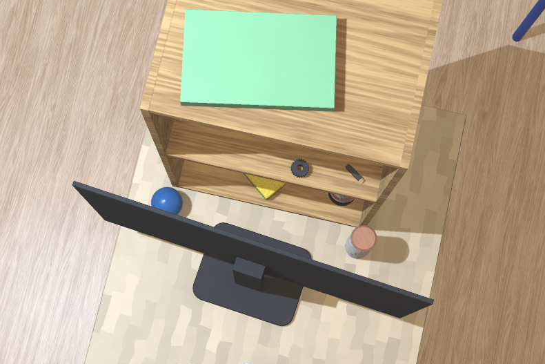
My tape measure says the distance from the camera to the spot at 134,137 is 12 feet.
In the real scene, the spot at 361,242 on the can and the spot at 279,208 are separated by 0.9 feet, point to point.
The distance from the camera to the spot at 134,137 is 12 feet.
